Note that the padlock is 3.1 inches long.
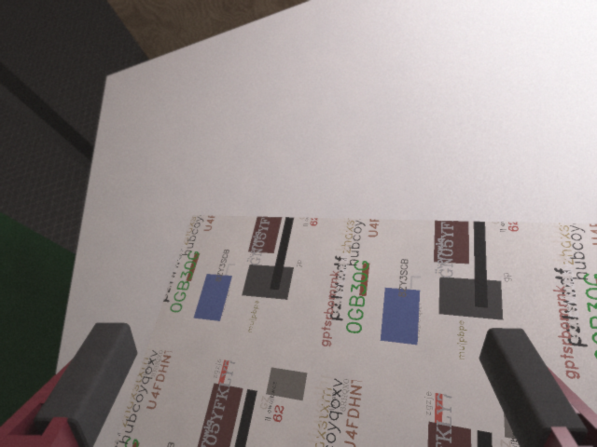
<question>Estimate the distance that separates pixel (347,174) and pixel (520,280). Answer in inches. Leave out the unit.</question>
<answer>4.9</answer>
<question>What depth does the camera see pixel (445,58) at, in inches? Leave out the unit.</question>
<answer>12.2</answer>
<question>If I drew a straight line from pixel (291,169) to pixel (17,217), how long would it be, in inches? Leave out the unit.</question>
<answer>75.3</answer>
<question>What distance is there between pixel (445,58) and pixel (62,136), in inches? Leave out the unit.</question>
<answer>67.3</answer>
